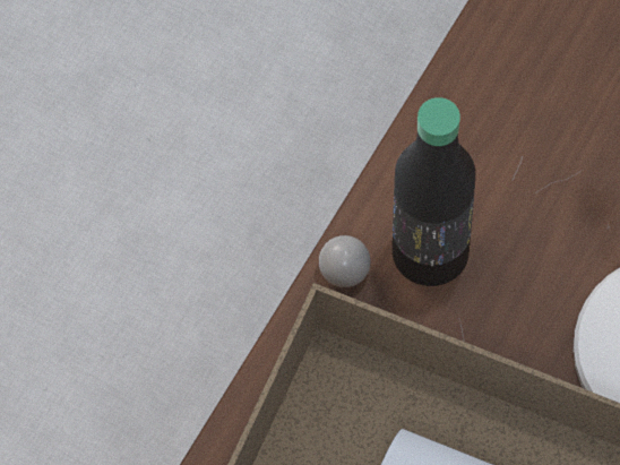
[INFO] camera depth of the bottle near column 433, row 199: 8 ft
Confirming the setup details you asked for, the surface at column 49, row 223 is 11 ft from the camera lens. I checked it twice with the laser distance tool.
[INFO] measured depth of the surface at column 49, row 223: 11 ft
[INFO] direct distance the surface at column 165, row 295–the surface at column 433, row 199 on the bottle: 4 ft
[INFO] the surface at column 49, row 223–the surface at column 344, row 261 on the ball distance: 3 ft
